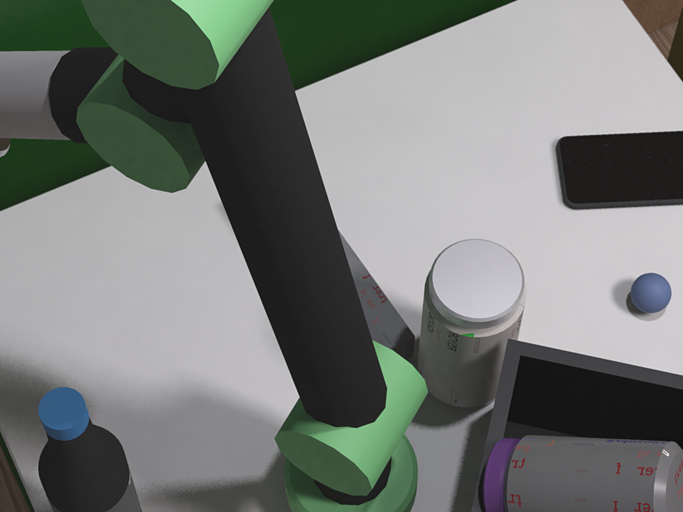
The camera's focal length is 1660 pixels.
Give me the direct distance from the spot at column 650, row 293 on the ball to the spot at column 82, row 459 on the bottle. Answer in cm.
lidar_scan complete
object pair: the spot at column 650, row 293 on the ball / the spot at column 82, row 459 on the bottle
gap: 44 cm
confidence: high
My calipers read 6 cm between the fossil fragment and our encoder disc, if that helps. 44 cm.
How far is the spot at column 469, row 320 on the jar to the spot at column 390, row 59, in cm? Approx. 33 cm.
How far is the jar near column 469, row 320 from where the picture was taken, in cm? Approx. 106 cm.
